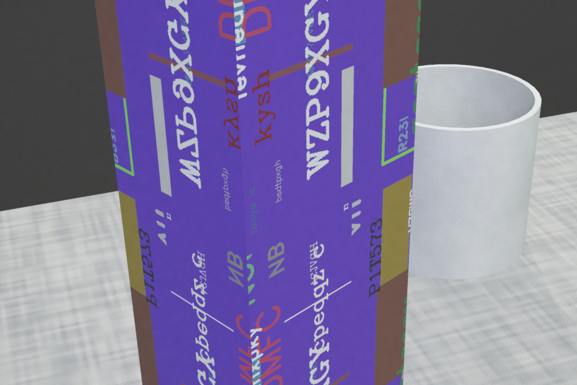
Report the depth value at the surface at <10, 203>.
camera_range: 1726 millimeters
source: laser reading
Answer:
1726 millimeters
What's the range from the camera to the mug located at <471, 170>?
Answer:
around 374 millimeters
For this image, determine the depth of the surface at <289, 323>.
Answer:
around 247 millimeters
